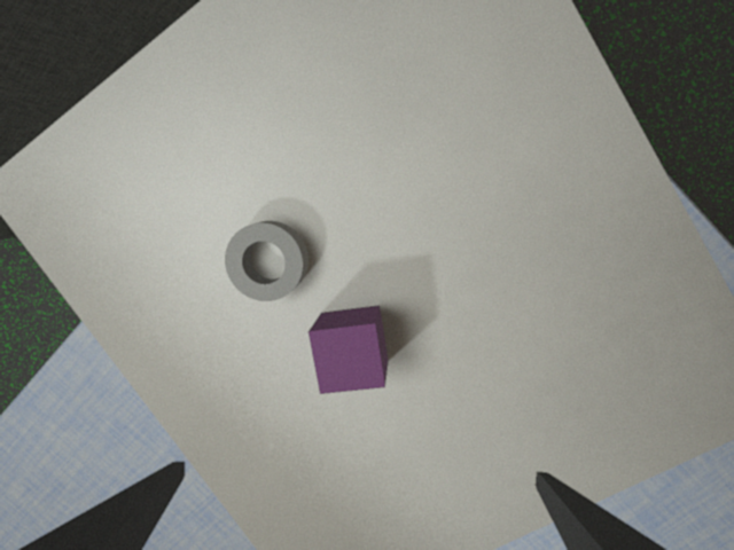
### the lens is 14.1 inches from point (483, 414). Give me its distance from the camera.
14.1 inches

